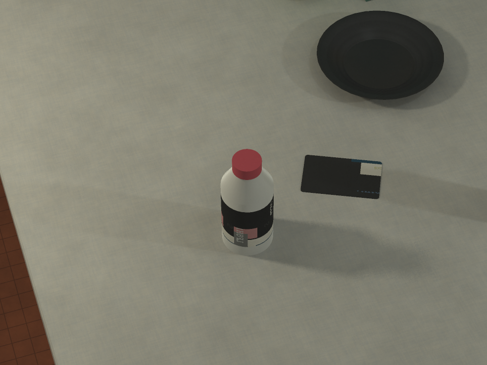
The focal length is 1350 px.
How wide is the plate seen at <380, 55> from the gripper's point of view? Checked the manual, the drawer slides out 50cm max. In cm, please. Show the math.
Depth ~ 158.9 cm
Edges: (316, 55), (443, 55)
Span in the image = 443 - 316 = 127 px
True span = depth * span in the image / focal length = 158.9 * 127 / 1350 = 14.9 cm
